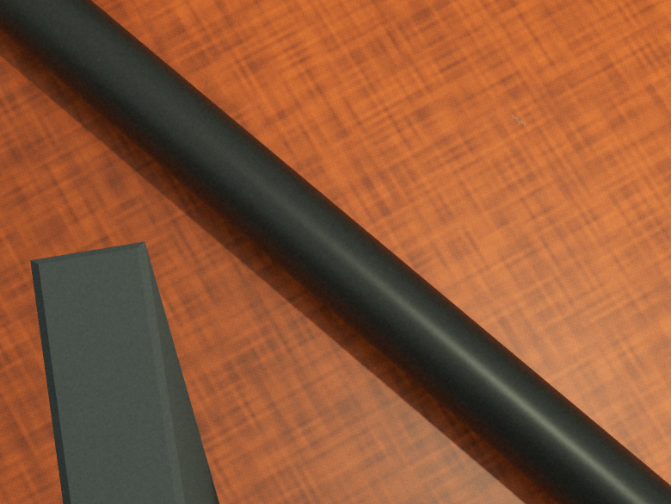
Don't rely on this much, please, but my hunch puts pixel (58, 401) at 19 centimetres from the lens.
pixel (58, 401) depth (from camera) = 24 centimetres
